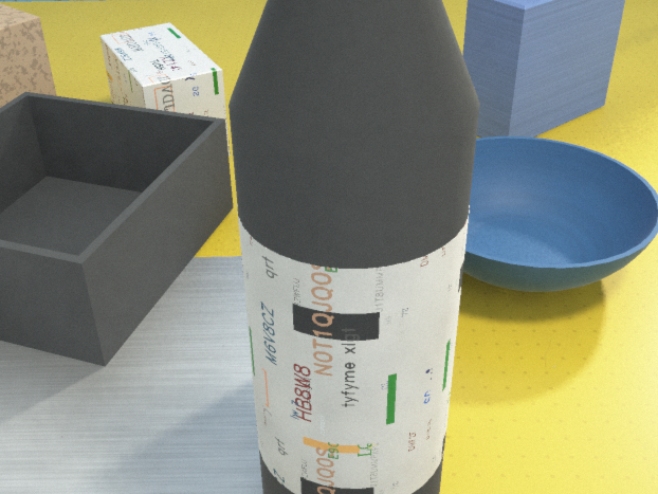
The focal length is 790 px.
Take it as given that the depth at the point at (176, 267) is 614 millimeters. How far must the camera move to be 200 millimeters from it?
414 millimeters.

